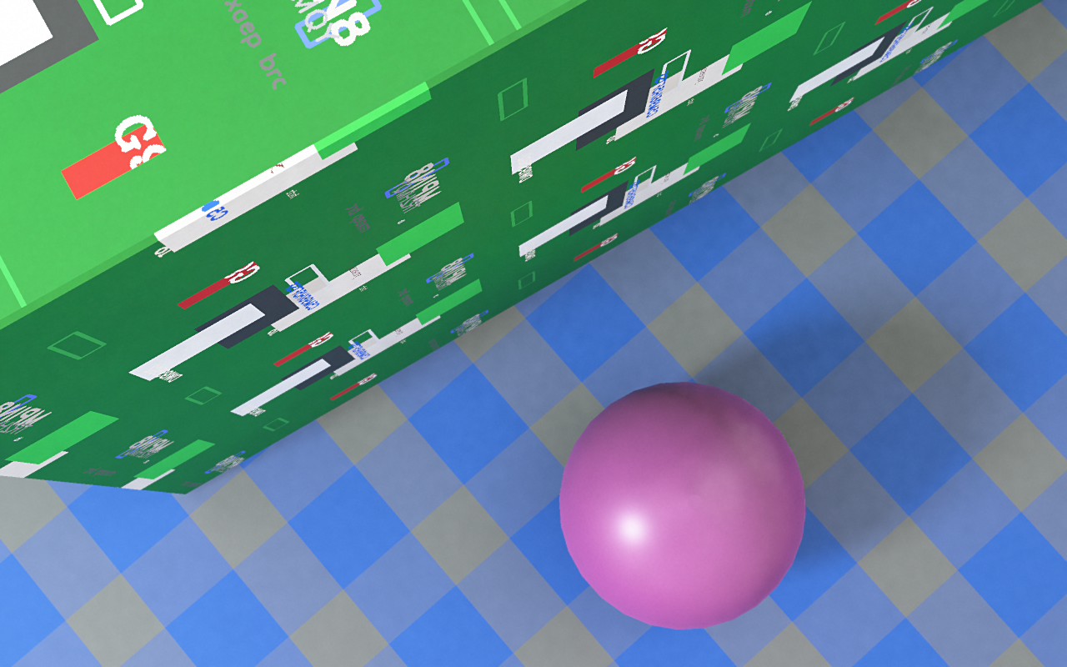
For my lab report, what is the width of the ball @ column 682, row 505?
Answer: roughly 54 mm
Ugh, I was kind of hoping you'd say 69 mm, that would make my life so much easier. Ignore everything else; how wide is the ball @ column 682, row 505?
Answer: roughly 54 mm
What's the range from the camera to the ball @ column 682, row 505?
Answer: roughly 286 mm
